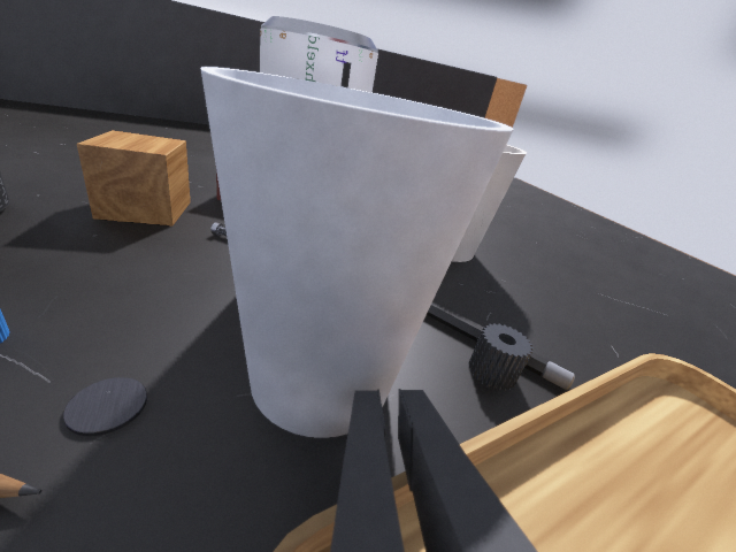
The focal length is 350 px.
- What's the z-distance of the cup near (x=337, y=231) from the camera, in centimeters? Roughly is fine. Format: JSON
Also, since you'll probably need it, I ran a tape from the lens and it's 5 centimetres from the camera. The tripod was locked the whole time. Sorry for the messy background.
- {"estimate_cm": 5}
